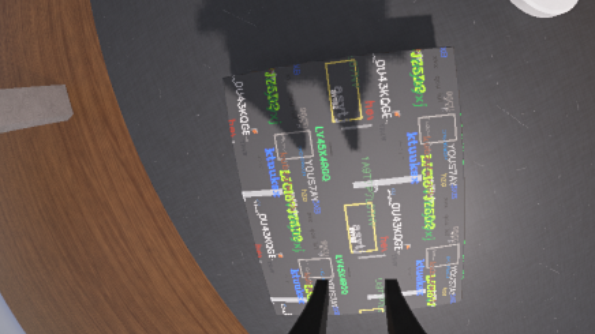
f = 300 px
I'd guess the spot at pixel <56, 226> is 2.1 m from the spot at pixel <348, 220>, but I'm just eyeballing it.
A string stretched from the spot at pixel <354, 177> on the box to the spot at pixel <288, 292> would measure 0.115 m.
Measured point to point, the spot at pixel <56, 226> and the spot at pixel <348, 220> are 1.875 m apart.
